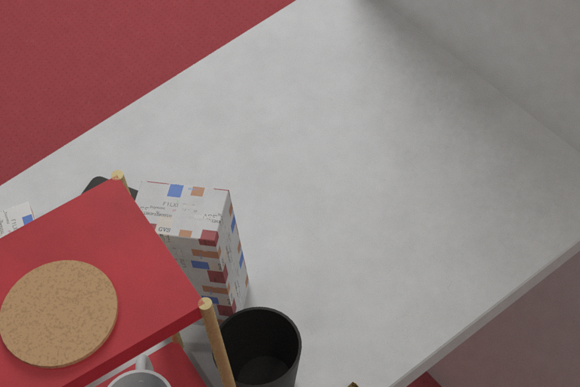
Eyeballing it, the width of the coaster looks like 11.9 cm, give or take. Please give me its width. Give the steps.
Depth: about 82.0 cm
Edge pixels: (7, 347), (110, 280)
Size in pixels = sqrt((110 - 7)^2 + (347 - 280)^2) = 123 px
Focal length: about 1040 px
True size = depth * size in pixels / focal length = 82.0 * 123 / 1040 = 9.7 cm
